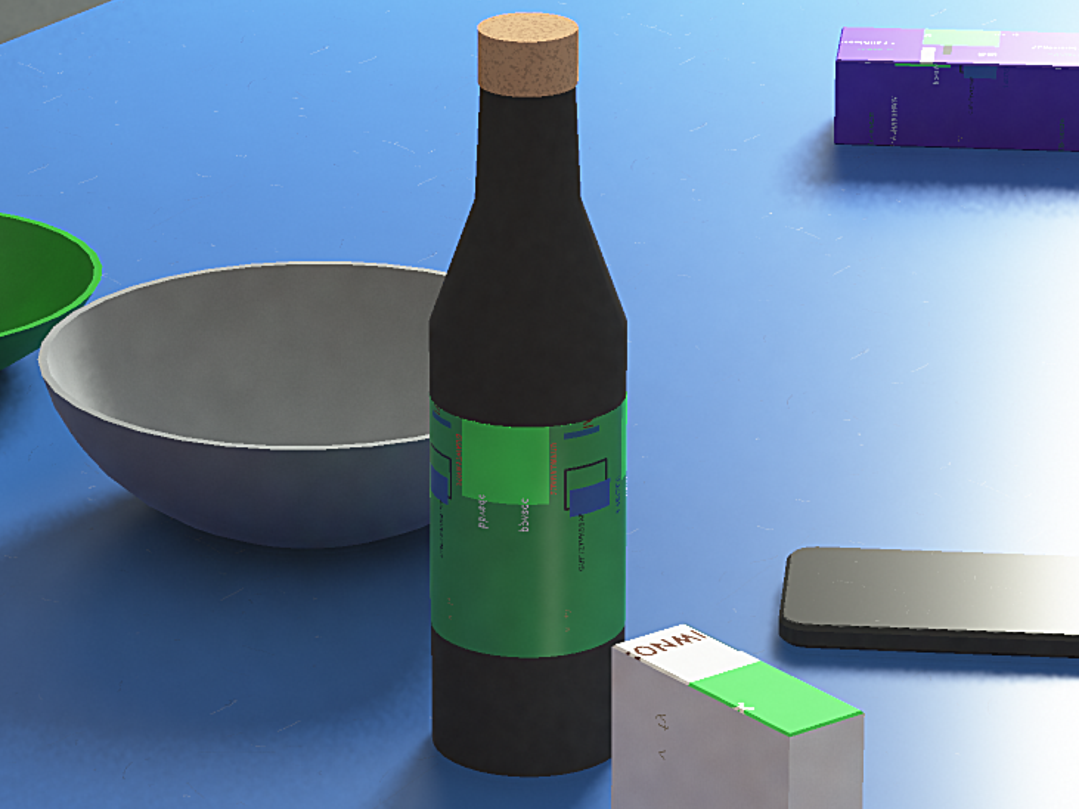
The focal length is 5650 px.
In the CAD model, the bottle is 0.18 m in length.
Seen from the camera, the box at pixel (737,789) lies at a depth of 1.23 m.
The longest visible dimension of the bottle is 0.18 m.
